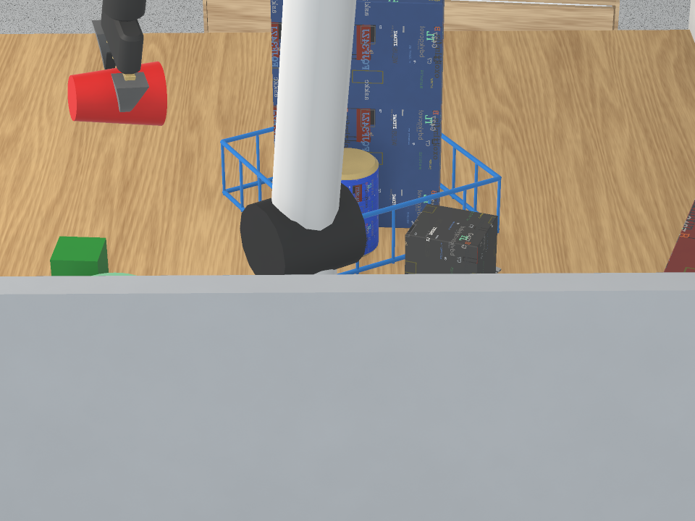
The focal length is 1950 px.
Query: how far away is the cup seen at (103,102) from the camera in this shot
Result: about 90.8 in
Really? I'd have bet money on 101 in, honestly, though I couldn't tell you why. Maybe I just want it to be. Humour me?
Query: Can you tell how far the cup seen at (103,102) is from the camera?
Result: about 90.8 in
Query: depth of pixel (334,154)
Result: about 76.3 in
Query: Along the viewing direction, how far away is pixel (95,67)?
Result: about 106.1 in
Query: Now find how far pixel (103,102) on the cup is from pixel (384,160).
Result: about 13.5 in
